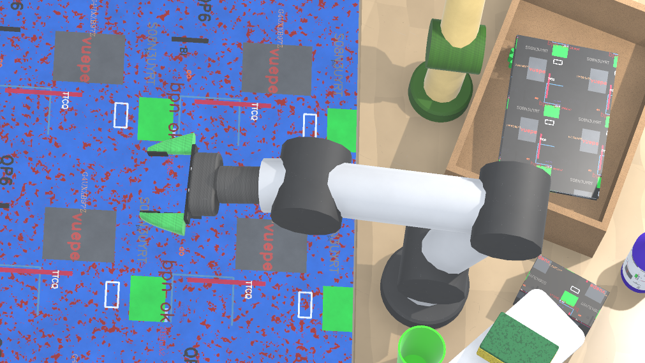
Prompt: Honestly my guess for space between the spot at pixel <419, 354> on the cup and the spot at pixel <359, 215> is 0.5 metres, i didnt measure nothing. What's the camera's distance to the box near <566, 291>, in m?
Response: Approximately 4.7 metres

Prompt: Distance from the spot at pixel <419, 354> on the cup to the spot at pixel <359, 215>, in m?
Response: Approximately 0.4 metres

